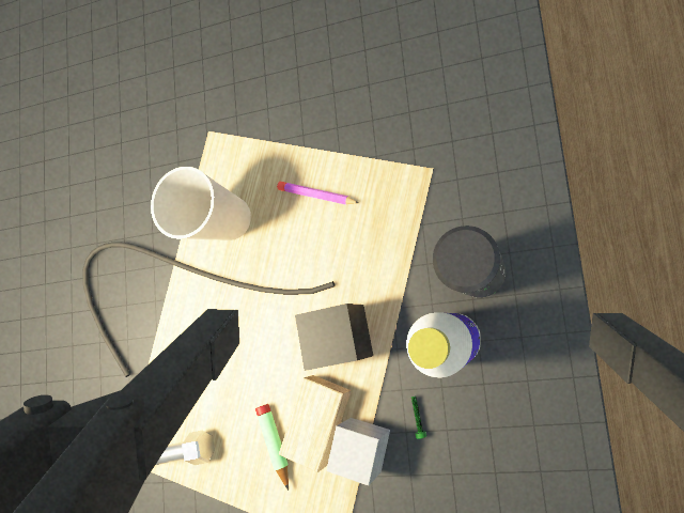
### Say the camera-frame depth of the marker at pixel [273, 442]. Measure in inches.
approximately 22 in

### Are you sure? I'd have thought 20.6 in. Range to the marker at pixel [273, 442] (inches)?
approximately 22 in

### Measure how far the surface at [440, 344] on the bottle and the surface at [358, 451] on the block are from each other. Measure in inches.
approximately 7.2 in

